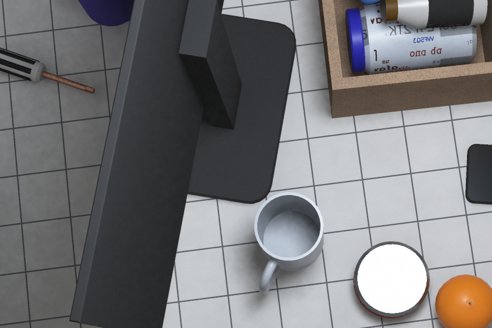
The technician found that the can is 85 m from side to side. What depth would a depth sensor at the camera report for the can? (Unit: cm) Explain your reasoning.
85 m can't be right, so I'll go by the picture.
Physical span ≈ 8.5 cm
Opposite edges: (353, 279), (429, 279)
Span in the image = 429 − 353 = 76 px
Focal length ≈ 1000 px
Depth = focal length × physical span ÷ span in the image = 1000 × 8.5 ÷ 76 = 111.8 cm
